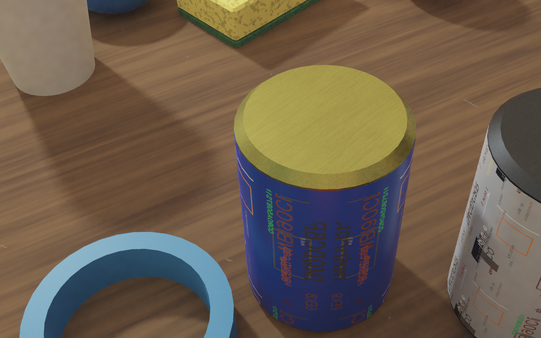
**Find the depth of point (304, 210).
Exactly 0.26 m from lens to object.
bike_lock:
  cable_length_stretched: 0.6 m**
0.26 m.

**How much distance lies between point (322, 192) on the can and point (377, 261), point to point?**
0.06 m.

